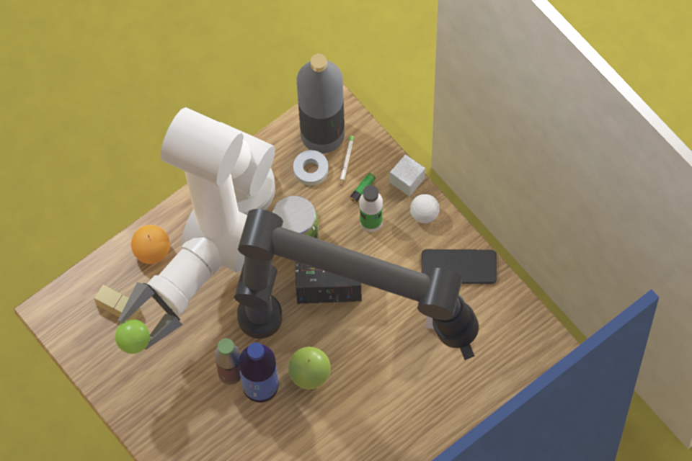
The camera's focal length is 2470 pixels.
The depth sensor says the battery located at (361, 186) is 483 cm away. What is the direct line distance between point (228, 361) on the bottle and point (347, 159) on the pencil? about 52 cm
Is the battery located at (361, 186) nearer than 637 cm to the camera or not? yes
